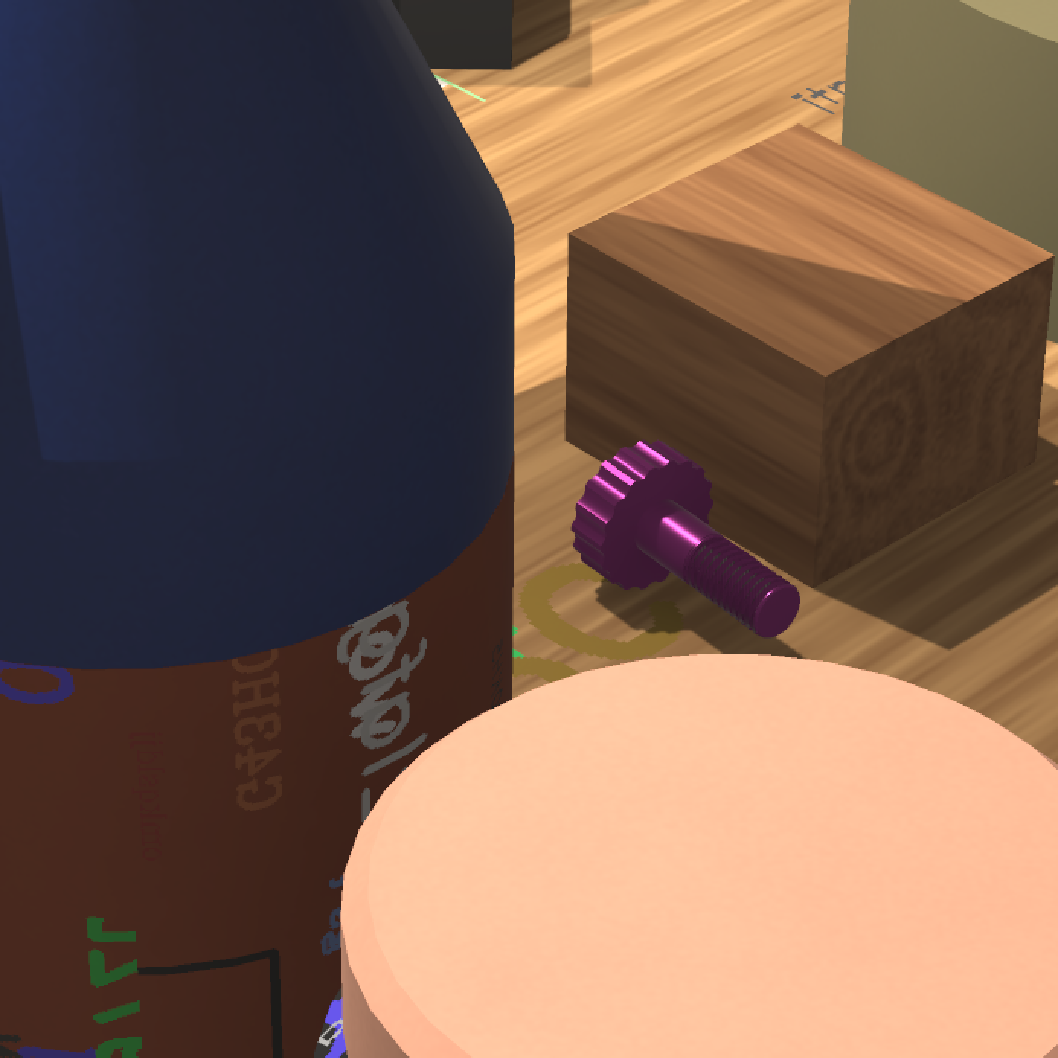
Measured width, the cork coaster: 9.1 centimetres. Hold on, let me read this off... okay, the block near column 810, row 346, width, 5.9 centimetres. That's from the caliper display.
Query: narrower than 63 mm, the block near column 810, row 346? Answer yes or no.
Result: yes
